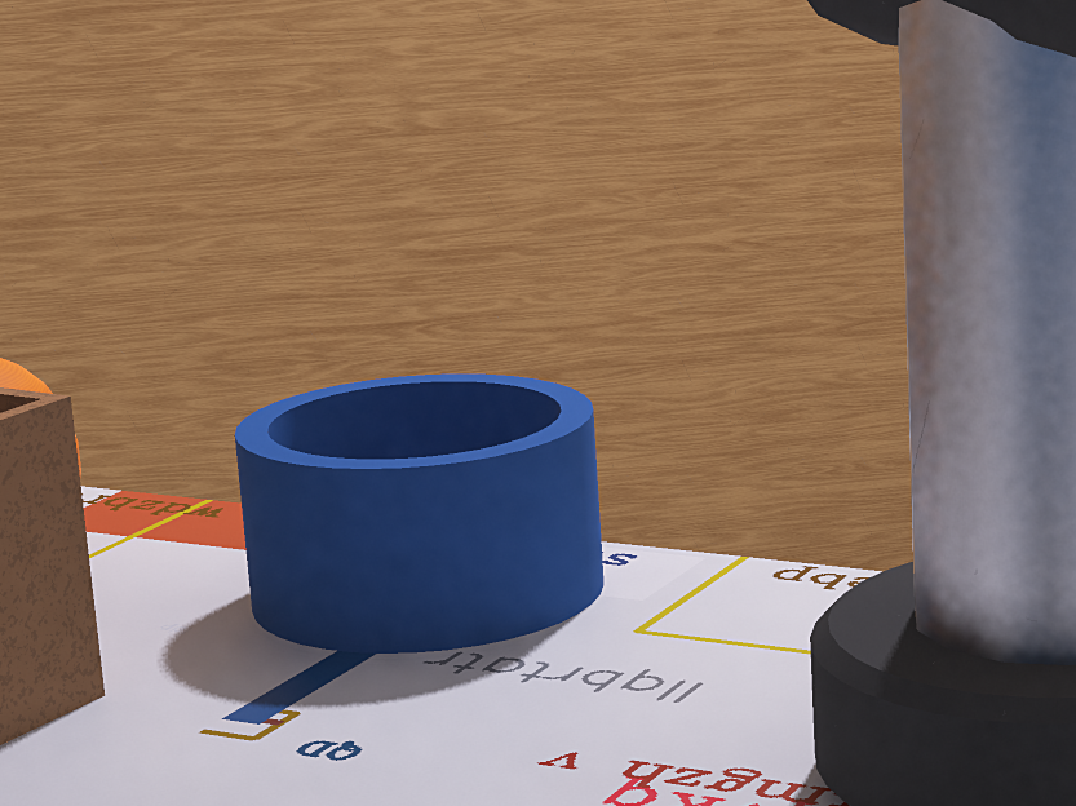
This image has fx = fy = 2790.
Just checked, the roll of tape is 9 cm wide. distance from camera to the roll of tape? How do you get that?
True size = 9.0 cm (from the question)
Endpoints: (244, 527), (598, 500)
Size in pixels = √((598 − 244)² + (527 − 500)²) = 355 px
Distance from the camera = focal length × true size ÷ size in pixels = 2790 × 9.0 ÷ 355 = 70.7 cm
